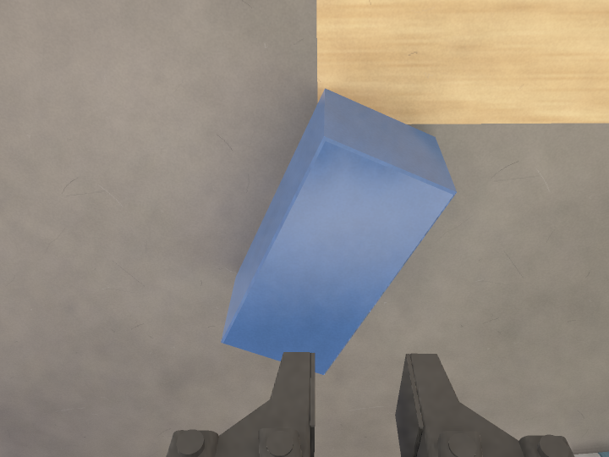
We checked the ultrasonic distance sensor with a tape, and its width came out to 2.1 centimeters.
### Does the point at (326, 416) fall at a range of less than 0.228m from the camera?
no

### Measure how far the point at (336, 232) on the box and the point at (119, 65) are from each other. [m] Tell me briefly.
Close to 0.089m.

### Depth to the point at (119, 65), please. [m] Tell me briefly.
About 0.164m from the camera.

